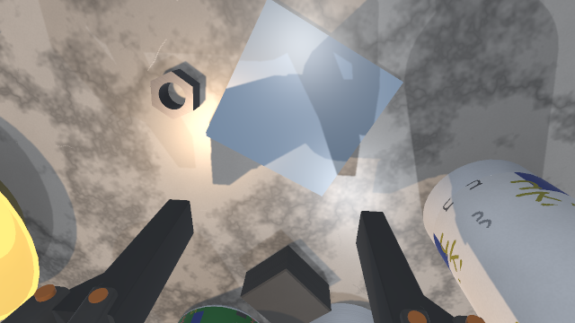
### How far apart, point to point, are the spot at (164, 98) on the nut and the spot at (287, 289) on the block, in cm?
about 12cm

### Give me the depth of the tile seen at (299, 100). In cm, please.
about 14cm

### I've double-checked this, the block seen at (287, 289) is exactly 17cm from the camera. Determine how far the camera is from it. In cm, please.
17cm

